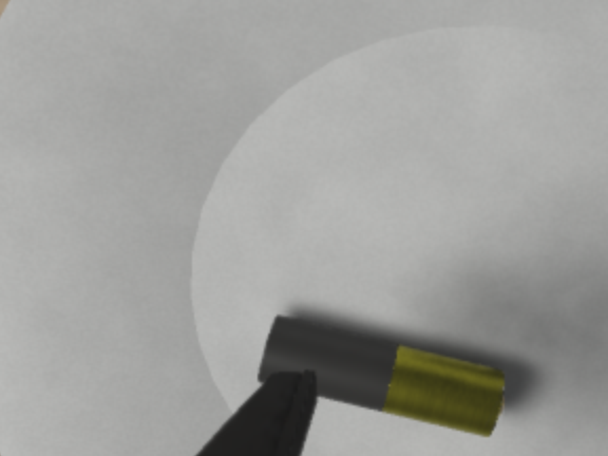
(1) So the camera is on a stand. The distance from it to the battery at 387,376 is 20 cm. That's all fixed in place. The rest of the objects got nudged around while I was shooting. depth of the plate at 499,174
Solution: approximately 19 cm
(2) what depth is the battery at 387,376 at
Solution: 20 cm
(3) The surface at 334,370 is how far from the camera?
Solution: approximately 20.1 cm
